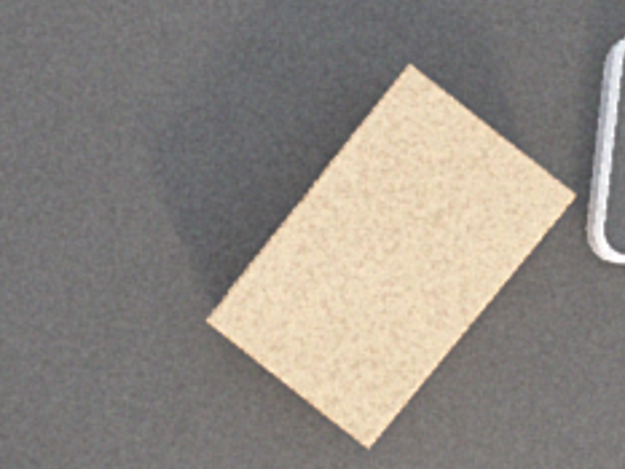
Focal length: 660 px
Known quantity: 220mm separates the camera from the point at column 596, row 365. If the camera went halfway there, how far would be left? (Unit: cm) 11 cm
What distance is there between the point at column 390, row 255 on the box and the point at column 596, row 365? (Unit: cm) about 8.2 cm
